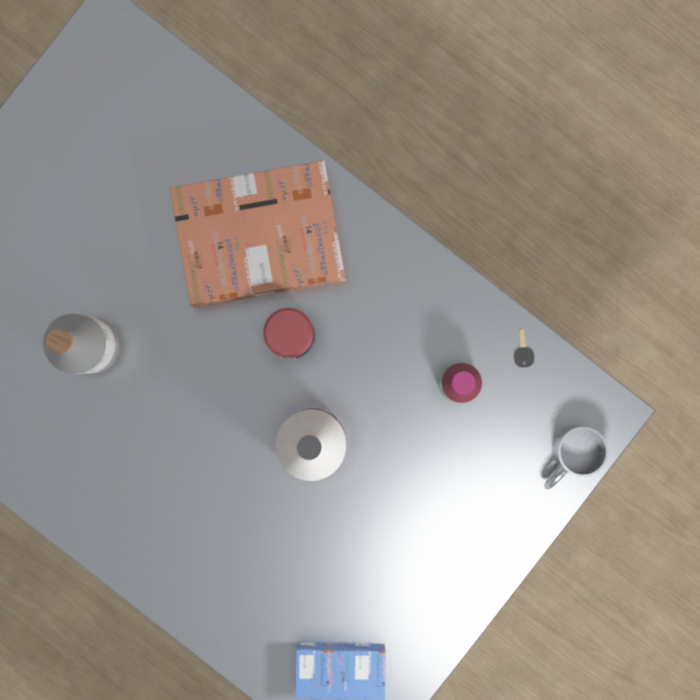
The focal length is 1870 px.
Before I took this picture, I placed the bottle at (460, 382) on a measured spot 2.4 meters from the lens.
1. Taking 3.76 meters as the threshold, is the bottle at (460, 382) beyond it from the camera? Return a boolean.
False
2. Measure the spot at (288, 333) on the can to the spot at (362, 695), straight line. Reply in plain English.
It comes to 0.48 meters.
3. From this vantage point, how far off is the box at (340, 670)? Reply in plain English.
That's 2.45 meters.
